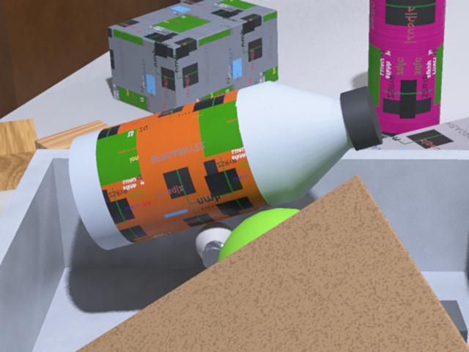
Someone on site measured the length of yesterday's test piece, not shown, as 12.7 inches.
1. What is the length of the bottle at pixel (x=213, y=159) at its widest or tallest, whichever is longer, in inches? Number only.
6.1
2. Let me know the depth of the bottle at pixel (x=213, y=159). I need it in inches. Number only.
22.1
